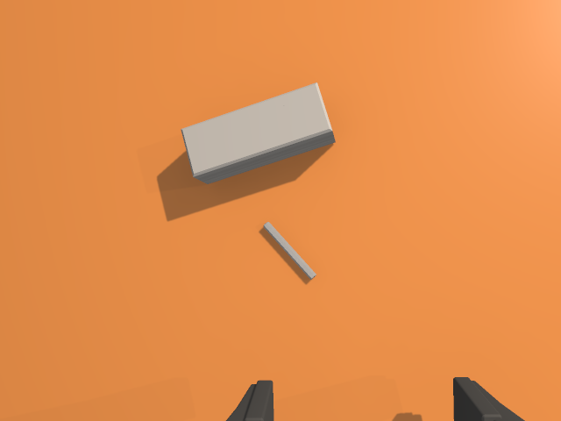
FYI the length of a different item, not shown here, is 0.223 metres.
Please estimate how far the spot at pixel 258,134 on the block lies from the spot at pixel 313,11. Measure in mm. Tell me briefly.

About 67 millimeters, straight-line.

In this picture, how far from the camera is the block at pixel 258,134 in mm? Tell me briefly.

Roughly 177 millimeters from the viewpoint.

